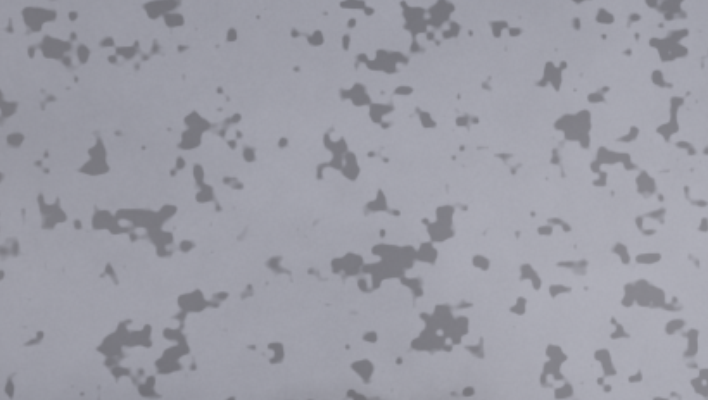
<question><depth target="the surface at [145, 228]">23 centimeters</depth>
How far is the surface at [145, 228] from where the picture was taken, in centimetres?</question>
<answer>23</answer>
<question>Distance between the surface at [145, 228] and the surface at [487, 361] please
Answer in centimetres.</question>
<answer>10.9</answer>
